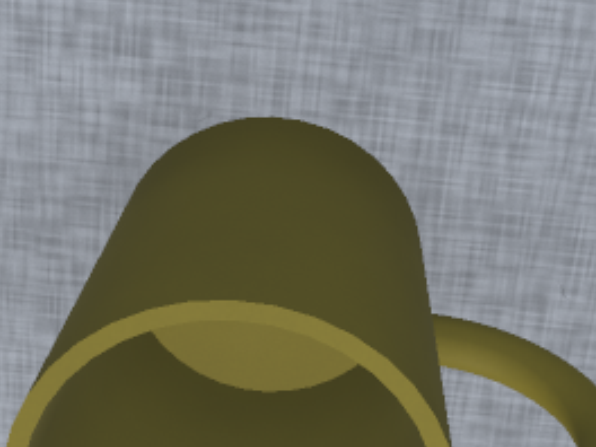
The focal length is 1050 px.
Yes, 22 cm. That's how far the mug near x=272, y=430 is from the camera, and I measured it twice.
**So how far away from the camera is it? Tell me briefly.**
Along the camera's viewing axis, the mug near x=272, y=430 is 22 cm out.

